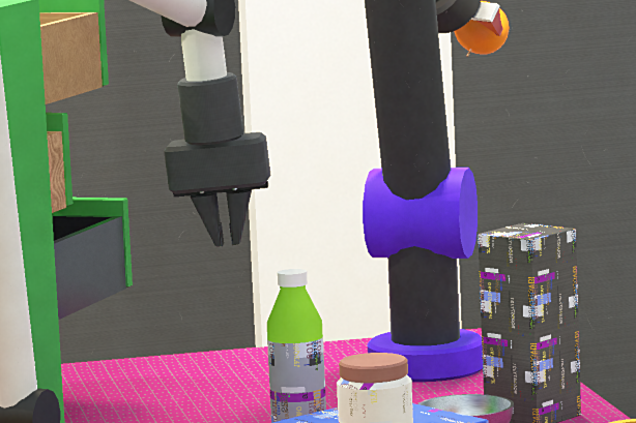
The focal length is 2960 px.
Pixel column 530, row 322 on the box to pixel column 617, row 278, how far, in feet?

8.7 feet.

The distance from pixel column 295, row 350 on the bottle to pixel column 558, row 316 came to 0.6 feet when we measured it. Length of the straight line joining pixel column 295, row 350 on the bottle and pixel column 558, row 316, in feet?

0.6 feet.

